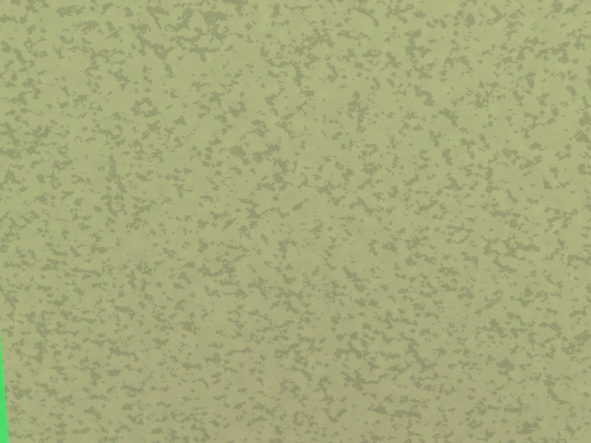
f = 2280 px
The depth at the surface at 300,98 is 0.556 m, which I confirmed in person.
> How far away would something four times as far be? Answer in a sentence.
That would be 2.224 m.
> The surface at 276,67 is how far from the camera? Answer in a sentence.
The camera is 0.551 m from the surface at 276,67.
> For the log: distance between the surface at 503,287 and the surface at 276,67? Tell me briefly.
Straight line: 0.085 m.
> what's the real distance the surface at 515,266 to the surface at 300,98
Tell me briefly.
Straight line: 0.072 m.
